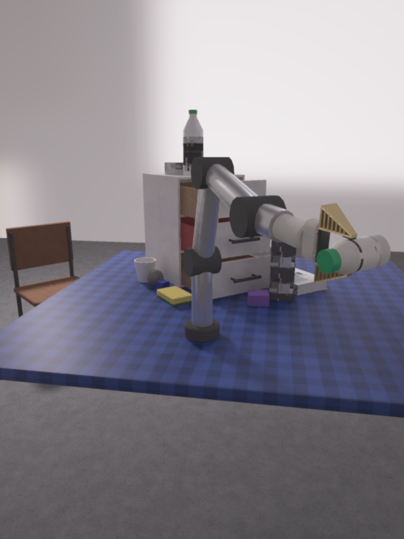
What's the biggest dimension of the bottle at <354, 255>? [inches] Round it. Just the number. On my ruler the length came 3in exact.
3
